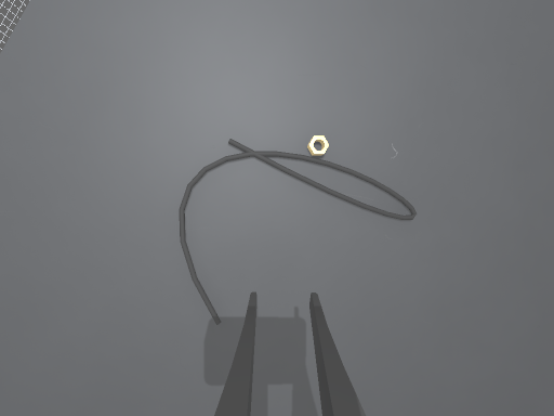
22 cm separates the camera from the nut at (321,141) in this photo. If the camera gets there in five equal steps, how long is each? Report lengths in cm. 4.4 centimeters.
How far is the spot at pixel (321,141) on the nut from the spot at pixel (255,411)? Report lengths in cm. 24.7 centimeters.
